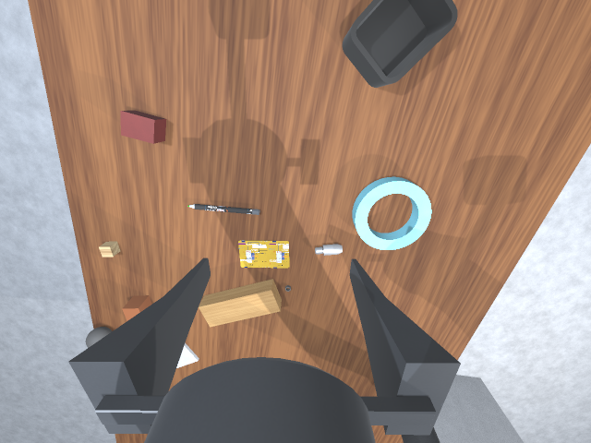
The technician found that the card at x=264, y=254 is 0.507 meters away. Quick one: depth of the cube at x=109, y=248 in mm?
484
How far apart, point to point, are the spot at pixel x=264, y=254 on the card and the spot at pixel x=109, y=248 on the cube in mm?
290
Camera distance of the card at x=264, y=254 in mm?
507
